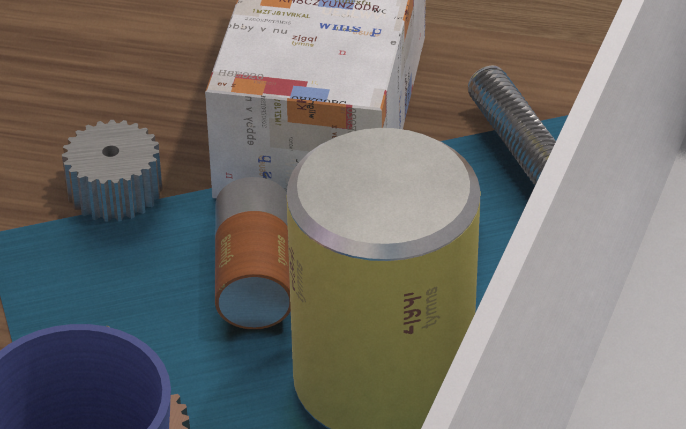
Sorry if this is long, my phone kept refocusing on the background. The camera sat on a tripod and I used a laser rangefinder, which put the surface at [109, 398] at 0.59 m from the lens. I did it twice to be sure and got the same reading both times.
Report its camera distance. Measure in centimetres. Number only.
59
